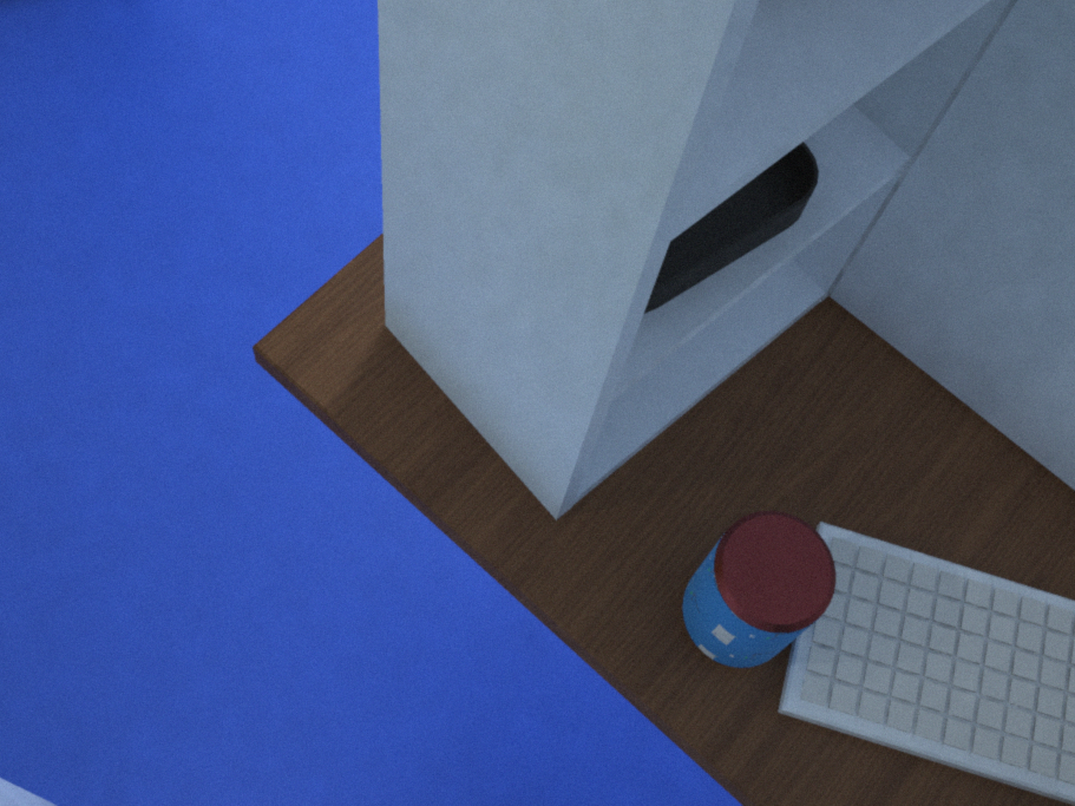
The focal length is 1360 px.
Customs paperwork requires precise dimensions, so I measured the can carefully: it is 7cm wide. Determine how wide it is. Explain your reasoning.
Actual span ~ 7.0 cm (your figure)
Answer: 7.0 cm
